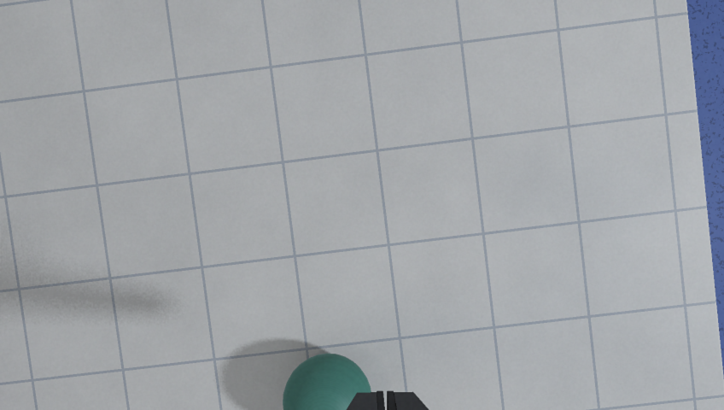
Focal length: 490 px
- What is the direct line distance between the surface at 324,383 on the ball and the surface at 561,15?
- About 0.215 meters.
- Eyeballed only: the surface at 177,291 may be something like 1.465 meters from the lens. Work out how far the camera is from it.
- About 0.257 meters.
